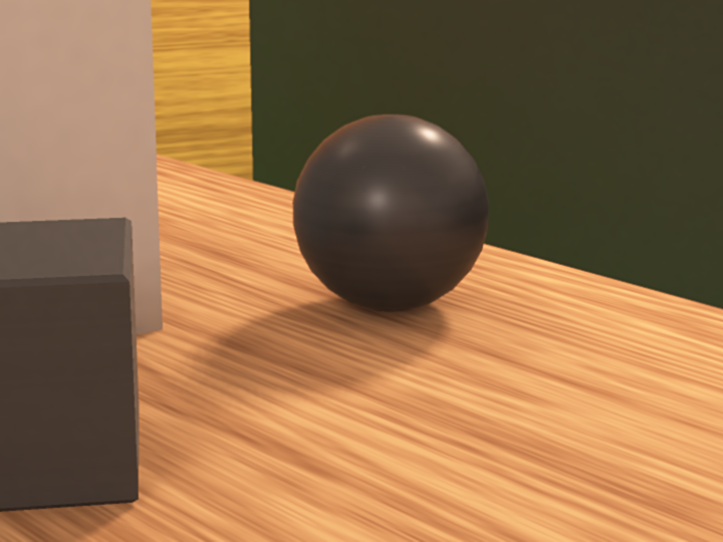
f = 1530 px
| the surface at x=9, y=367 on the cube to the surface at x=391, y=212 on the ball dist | 118 mm |
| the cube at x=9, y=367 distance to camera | 267 mm |
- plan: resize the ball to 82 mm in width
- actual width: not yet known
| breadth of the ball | 48 mm |
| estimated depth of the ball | 361 mm |
